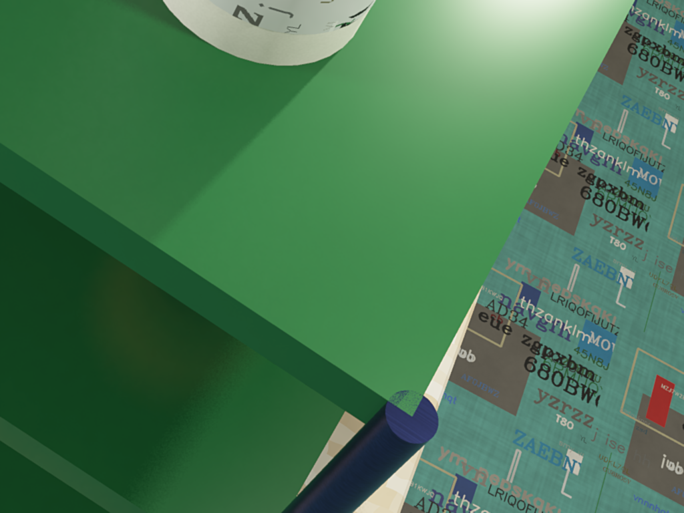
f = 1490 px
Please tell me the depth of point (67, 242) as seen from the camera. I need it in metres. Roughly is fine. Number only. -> 0.53
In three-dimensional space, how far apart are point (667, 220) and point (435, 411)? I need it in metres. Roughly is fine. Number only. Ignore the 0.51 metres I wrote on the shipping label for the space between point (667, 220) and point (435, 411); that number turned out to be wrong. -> 1.75
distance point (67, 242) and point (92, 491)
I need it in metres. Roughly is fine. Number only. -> 0.09
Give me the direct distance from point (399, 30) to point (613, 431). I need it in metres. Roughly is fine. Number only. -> 1.48
